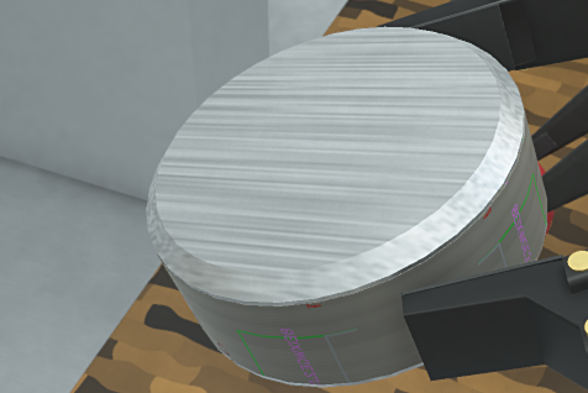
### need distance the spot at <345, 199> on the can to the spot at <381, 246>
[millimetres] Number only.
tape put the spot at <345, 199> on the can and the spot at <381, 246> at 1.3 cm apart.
13

